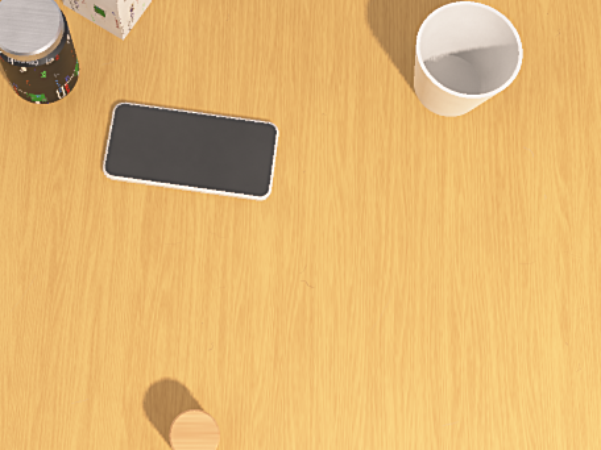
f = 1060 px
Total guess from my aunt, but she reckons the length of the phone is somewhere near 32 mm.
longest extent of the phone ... 151 mm
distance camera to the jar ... 871 mm
